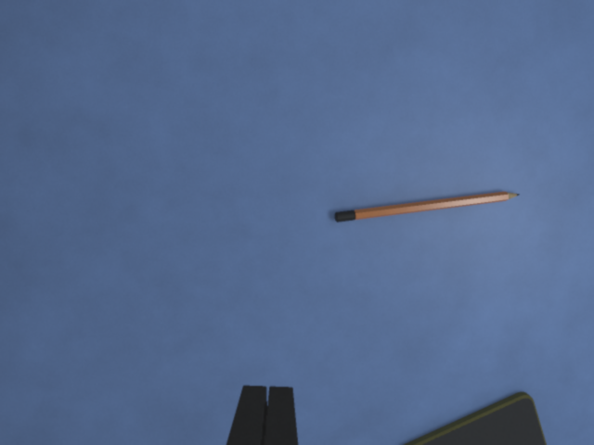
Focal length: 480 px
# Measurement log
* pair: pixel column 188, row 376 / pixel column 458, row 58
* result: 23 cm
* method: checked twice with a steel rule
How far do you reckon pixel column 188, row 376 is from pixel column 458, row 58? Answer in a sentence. The distance from pixel column 188, row 376 to pixel column 458, row 58 is 23 cm.
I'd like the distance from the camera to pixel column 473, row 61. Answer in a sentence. Measured from the camera, pixel column 473, row 61 is 25.8 cm away.
